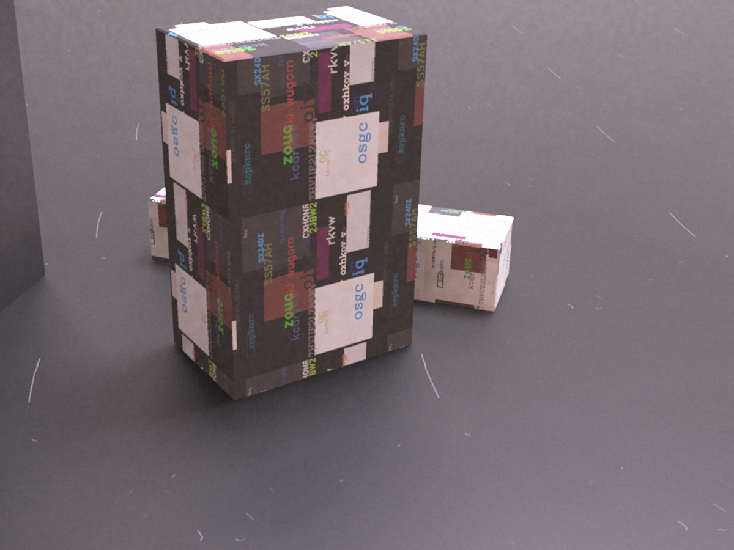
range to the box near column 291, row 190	0.468 m.
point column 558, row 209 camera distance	0.722 m.
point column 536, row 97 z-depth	0.966 m.
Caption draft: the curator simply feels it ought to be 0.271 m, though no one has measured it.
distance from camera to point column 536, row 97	0.966 m.
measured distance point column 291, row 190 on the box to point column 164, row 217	0.171 m.
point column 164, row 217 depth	0.617 m.
